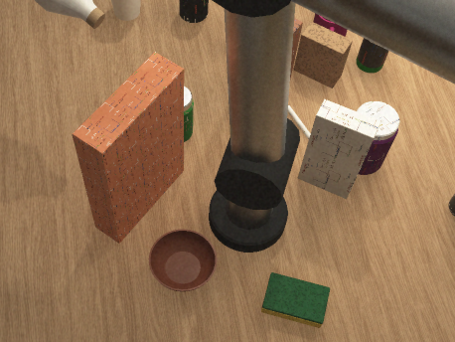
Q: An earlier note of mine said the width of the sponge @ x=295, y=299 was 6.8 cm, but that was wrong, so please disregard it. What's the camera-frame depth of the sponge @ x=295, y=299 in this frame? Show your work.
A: True size ≈ 6.9 cm
Opposite edges: (291, 319), (301, 281)
Size in pixels = √((301 − 291)² + (319 − 281)²) = 39 px
Focal length ≈ 650 px
Distance from the camera = focal length × true size / size in pixels = 650 × 6.9 / 39 = 115.0 cm
